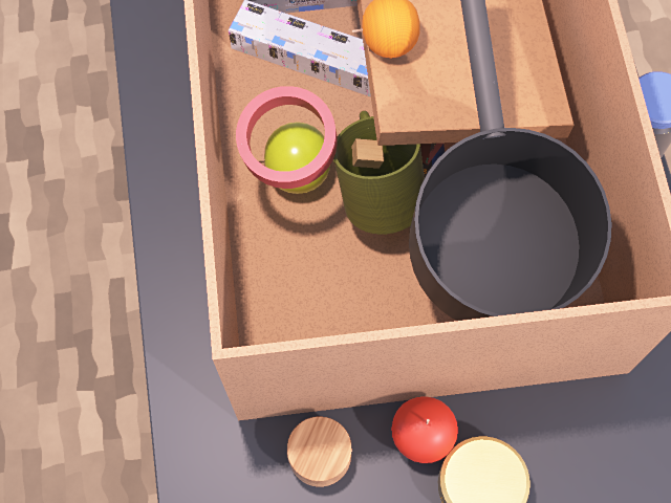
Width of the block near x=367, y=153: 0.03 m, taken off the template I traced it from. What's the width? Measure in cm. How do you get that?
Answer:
Actual size = 3.0 cm (given)
There's nothing to calculate: the width is 3.0 cm.
